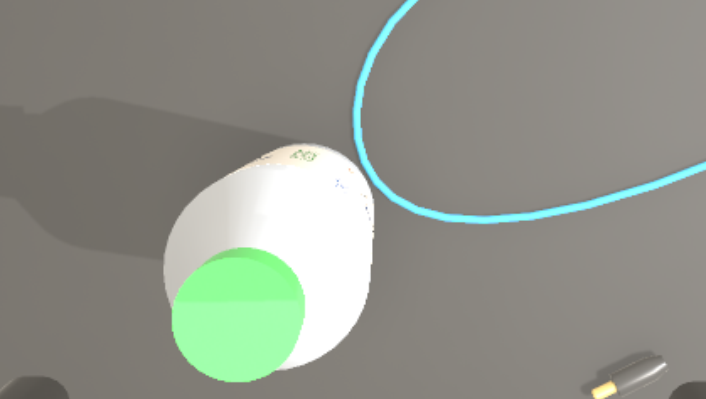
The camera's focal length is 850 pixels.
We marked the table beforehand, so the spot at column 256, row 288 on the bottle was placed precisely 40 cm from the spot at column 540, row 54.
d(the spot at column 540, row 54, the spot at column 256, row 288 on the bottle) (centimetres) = 40
